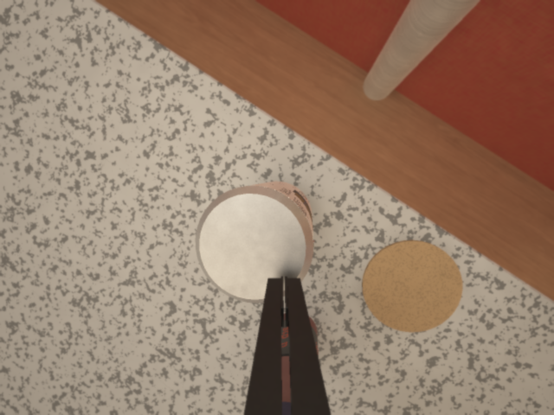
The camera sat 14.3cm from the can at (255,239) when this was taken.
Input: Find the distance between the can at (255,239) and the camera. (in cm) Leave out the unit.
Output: 14.3
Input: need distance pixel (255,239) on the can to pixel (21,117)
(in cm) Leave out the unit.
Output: 30.5
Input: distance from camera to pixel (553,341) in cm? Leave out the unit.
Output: 24.5
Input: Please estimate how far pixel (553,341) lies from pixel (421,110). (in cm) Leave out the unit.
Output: 76.9
